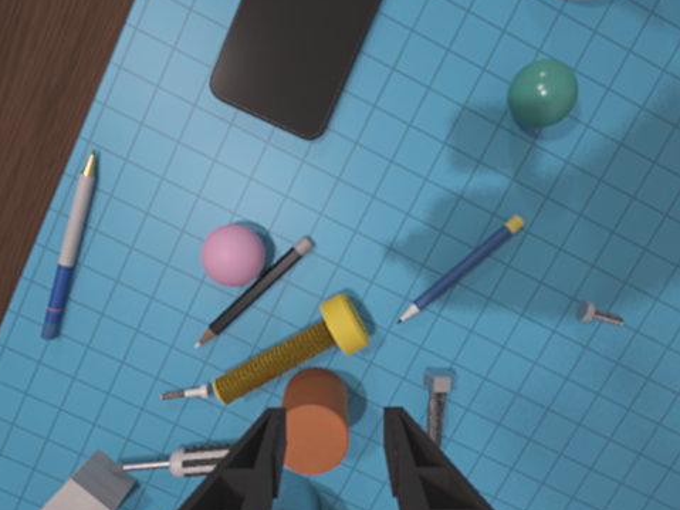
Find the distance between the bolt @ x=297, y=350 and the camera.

Roughly 30.9 centimeters.

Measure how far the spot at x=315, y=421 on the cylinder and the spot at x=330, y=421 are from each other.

Roughly 0.8 centimeters.

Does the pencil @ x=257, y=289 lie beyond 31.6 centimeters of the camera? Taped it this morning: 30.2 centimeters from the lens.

No.

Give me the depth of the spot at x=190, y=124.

Roughly 29.5 centimeters.

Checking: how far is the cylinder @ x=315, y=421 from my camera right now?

Roughly 26.5 centimeters.

